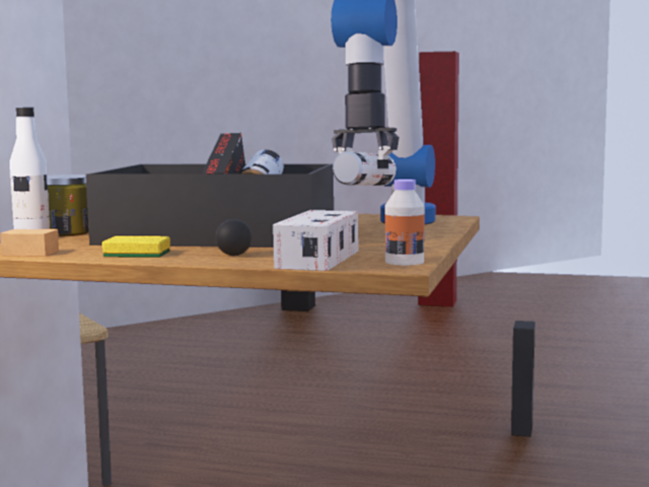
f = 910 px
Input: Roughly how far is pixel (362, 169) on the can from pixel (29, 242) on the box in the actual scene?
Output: 0.5 m
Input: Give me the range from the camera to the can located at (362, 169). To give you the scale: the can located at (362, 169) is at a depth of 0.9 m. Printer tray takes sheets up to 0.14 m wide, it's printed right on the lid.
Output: 0.9 m
